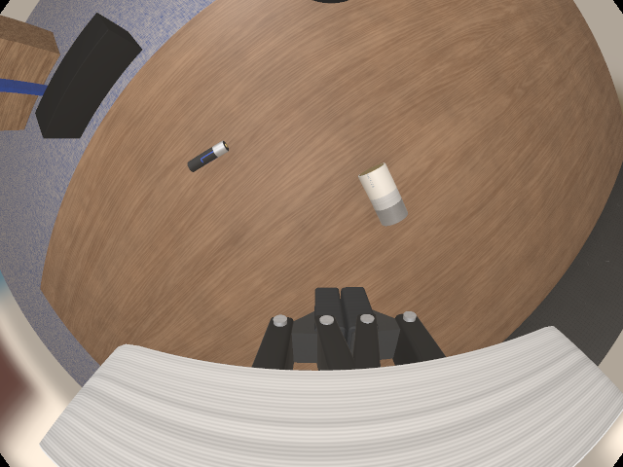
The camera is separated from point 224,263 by 0.28 m.
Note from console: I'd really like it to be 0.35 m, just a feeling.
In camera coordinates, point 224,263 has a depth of 0.28 m.
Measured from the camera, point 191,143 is 0.24 m away.
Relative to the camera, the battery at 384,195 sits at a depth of 0.23 m.
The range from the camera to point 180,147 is 0.24 m.
